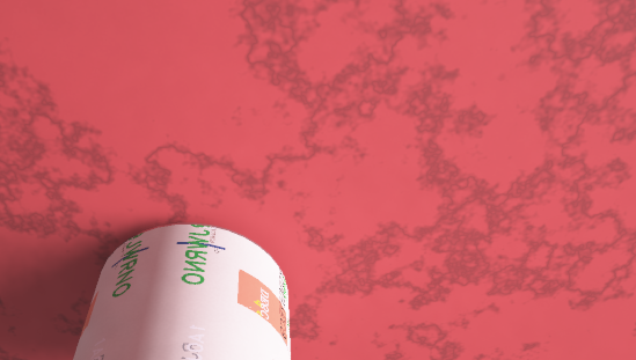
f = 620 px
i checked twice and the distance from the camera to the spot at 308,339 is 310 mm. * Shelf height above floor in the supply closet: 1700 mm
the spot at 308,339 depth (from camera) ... 310 mm.
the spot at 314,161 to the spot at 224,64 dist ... 54 mm.
